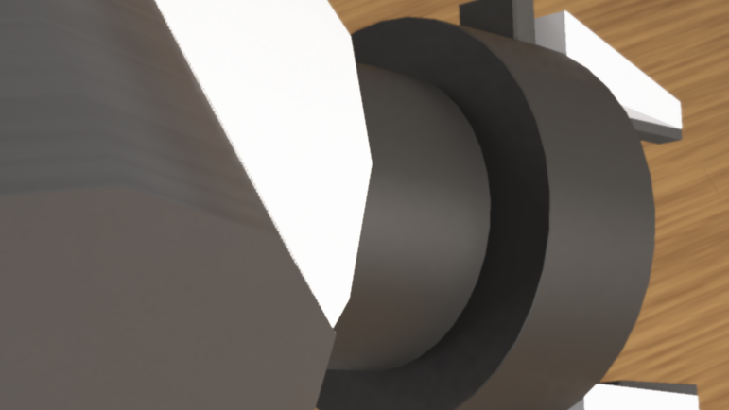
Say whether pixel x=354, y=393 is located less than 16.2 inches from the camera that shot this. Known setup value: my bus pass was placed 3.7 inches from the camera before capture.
yes
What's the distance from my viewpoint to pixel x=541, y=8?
approx. 77.8 inches
